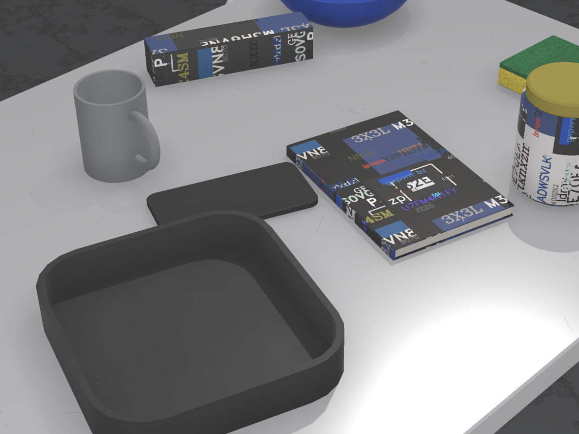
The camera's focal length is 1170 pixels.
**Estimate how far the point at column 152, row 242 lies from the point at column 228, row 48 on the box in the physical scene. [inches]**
~13.5 inches

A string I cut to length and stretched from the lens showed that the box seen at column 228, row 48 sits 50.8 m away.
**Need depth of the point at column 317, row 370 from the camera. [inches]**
Looks like 34.8 inches.

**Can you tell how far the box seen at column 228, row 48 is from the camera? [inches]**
I think there's been a mix-up: it looks like 50.8 inches, not 50.8 m.

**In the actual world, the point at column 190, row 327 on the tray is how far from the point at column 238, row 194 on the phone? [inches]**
It comes to 7.2 inches.

